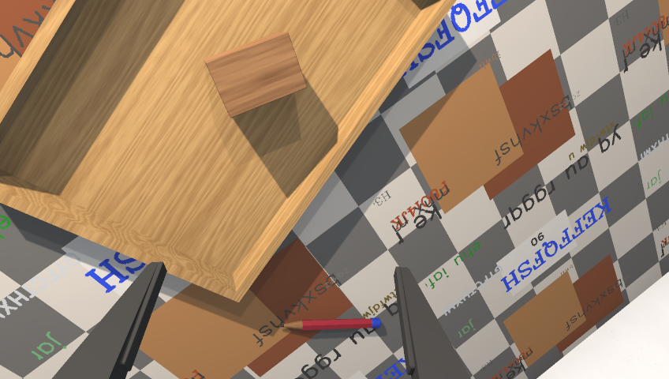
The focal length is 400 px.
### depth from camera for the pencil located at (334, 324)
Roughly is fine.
The pencil located at (334, 324) sits 38 cm from the camera.

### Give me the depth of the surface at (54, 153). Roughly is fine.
The surface at (54, 153) has a depth from the camera of 26 cm.

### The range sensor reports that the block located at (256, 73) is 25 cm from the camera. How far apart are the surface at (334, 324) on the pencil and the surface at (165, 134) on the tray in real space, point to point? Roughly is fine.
In the real scene, the surface at (334, 324) on the pencil and the surface at (165, 134) on the tray are separated by 23 cm, point to point.

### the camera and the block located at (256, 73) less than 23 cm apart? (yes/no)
No.

